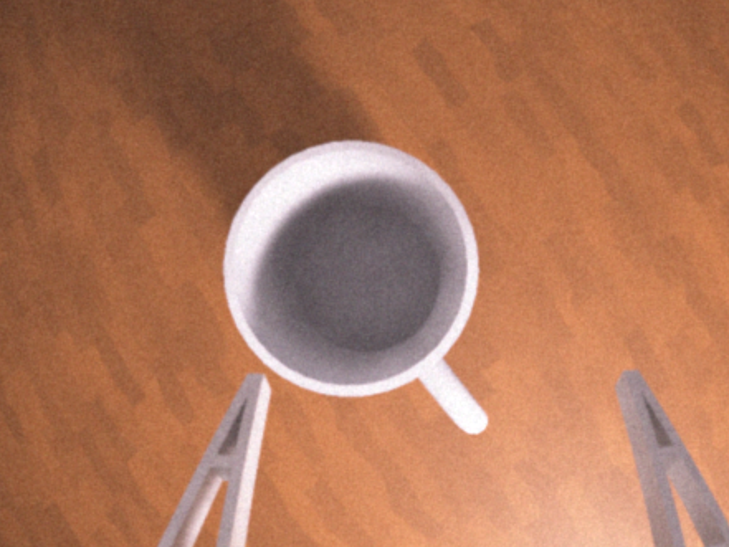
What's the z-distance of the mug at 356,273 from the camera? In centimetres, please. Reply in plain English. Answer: It's roughly 22.9 cm from the lens.
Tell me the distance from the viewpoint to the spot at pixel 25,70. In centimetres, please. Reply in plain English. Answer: 25.5 cm.
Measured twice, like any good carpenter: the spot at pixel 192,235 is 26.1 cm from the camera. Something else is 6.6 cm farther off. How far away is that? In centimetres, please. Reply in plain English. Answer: It works out to 32.7 cm.
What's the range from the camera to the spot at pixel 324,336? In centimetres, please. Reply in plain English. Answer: 24.9 cm from the camera.
